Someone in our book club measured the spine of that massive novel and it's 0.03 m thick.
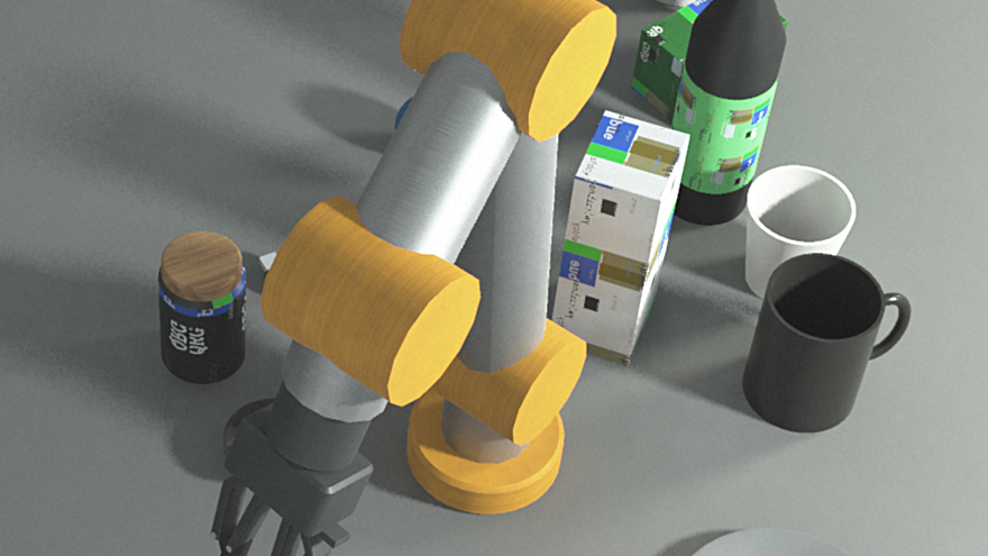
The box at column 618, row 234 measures 0.08 m across.
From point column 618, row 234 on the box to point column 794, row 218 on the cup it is 0.24 m.
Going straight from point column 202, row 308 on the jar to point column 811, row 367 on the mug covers 0.47 m.
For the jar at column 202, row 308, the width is 0.07 m.
